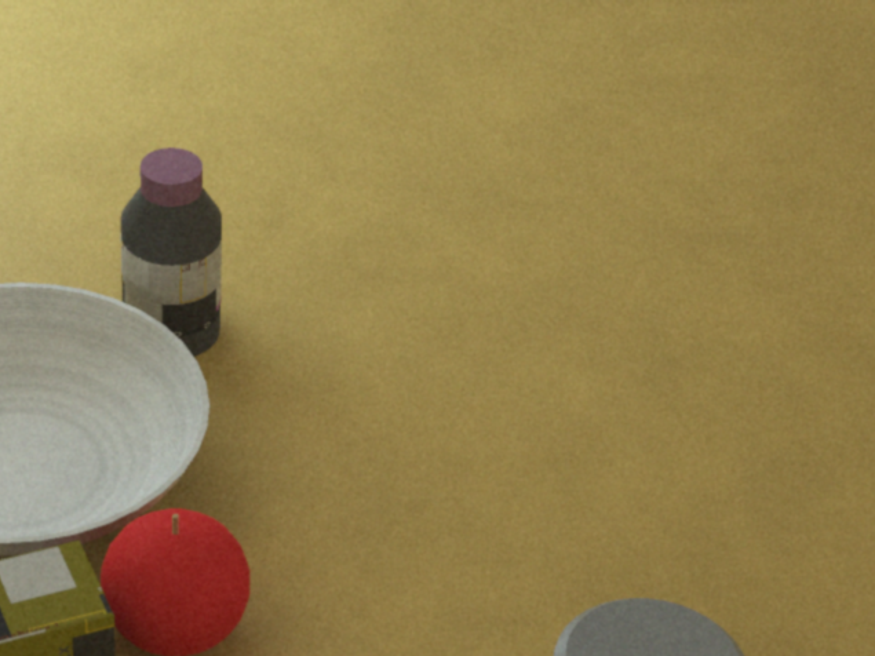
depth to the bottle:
113 cm.
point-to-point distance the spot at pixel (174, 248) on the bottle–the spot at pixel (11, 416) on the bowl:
11 cm.
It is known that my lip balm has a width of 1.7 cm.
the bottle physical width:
5 cm.
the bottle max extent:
9 cm.
